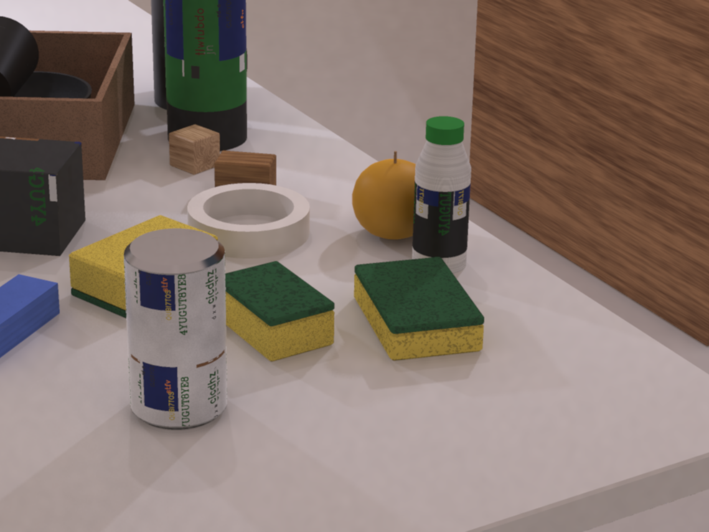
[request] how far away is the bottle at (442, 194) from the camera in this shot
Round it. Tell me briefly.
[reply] 1.34m.
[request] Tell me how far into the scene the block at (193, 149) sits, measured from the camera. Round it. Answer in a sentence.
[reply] Its depth is about 1.54m.
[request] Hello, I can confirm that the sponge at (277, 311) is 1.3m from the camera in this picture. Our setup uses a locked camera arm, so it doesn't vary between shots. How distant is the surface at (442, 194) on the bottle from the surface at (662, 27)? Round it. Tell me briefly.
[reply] 1.38m
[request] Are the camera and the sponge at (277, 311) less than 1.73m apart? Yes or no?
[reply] yes
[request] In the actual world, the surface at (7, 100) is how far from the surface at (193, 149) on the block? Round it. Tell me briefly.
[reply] Straight line: 0.18m.
